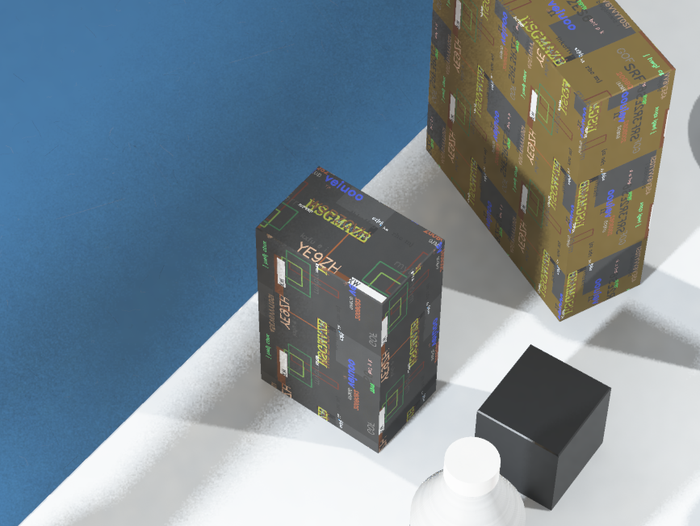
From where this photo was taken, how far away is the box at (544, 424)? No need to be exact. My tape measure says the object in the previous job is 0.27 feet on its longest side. 5 feet.
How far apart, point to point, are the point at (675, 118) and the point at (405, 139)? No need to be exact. 3 feet.
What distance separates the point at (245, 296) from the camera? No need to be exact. 8 feet.
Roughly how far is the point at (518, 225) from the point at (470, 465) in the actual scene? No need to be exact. 1 foot.
